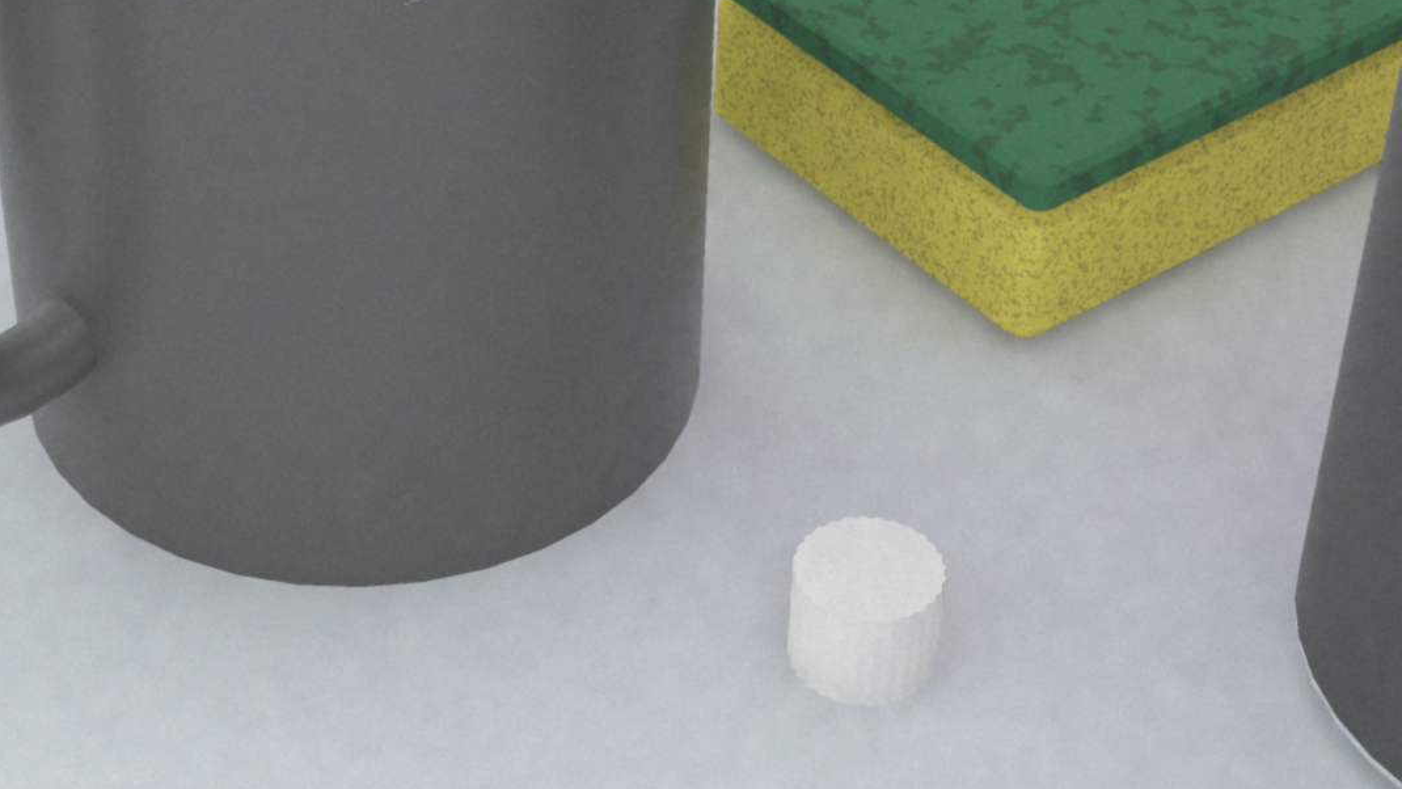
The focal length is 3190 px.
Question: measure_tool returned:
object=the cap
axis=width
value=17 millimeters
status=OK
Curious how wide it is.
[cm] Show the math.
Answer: Actual size = 1.7 cm, as given
No estimate is needed, so the answer is 1.7 cm.
